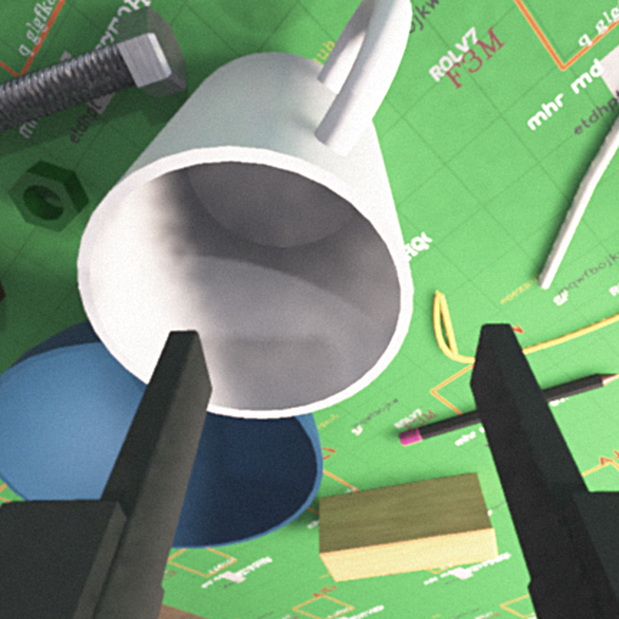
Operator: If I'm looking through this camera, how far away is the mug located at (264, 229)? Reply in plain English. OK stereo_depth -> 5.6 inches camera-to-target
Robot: That's 5.6 inches.
